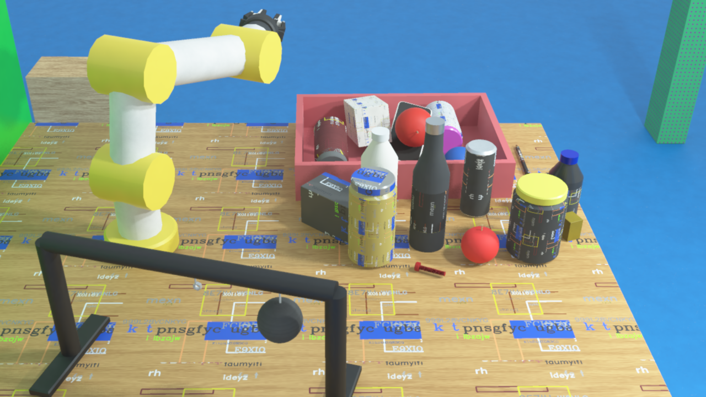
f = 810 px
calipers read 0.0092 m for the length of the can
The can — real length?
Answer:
About 0.14 m, going by the photo. Is 0.0092 m a typo?
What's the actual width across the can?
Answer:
0.05 m
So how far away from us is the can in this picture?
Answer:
1.4 m
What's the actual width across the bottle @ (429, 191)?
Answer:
0.06 m
